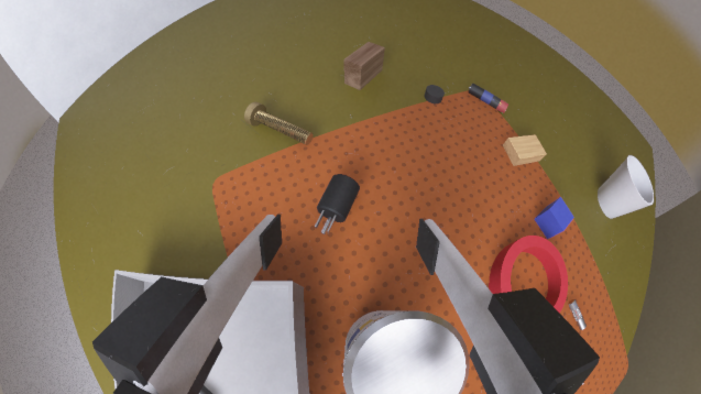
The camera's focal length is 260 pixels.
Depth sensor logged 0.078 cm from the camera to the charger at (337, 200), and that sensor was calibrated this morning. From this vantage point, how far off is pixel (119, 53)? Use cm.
44 cm
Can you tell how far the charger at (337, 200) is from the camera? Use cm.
That 0.078 cm doesn't fit this picture. I'd estimate 24 cm.
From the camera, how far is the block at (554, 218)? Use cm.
23.3 cm
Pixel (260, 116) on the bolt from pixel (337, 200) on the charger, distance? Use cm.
15.6 cm
